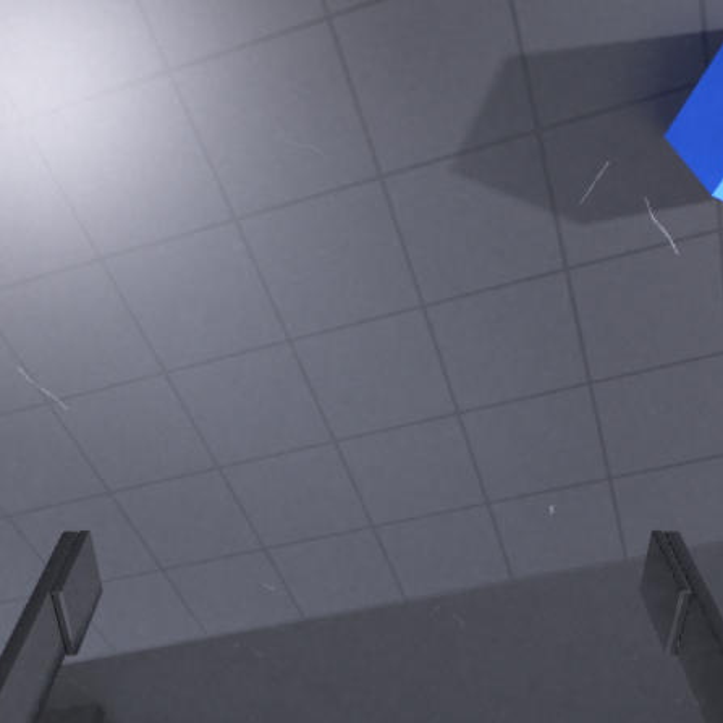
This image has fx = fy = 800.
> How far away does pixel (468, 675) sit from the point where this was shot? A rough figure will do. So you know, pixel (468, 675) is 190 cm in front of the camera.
The stated value is 190 cm.
